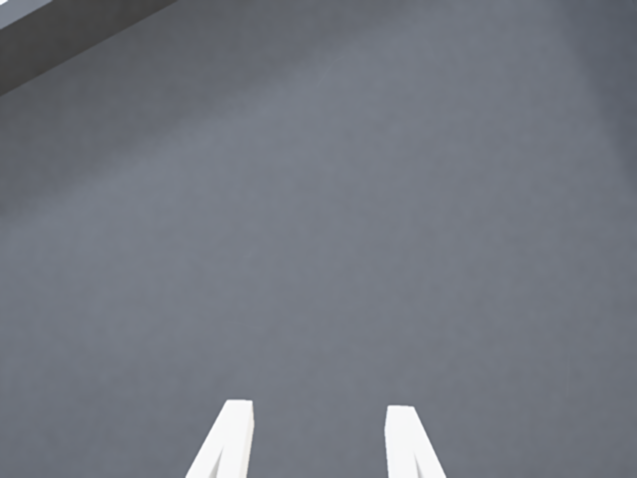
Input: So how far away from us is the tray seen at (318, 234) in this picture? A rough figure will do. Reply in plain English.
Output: About 0.15 m.
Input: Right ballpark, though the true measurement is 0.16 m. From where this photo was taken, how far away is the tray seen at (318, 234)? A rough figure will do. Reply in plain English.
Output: Depth: 0.16 m.
